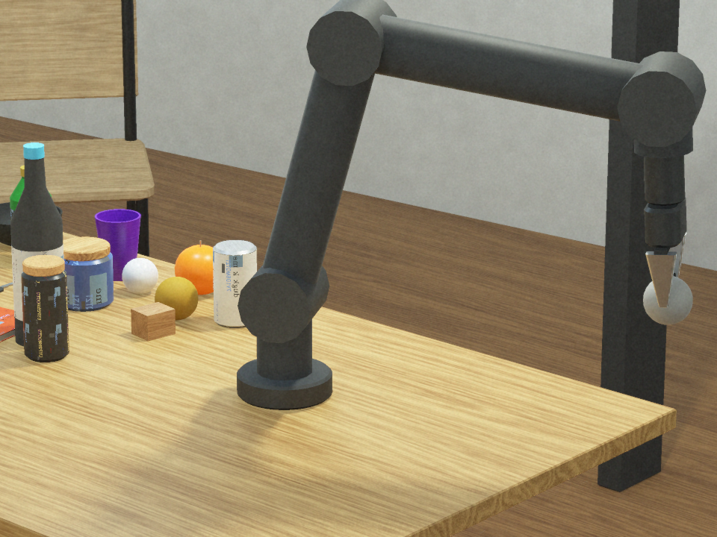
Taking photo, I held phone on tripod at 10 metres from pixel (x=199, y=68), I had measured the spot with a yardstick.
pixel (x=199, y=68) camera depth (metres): 10
